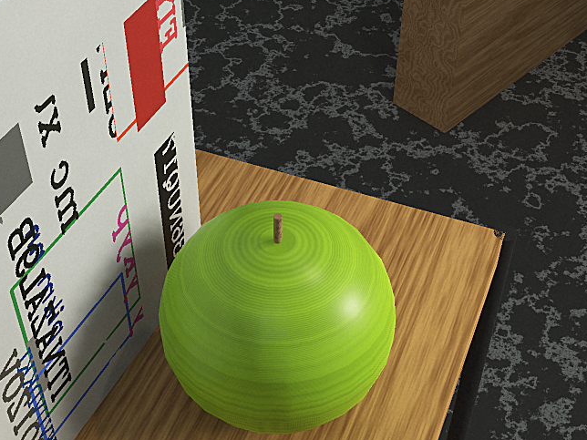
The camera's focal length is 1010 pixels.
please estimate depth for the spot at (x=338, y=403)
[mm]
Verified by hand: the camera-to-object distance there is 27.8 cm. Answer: 278 mm.
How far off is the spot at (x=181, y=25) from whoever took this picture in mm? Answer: That's 283 mm.
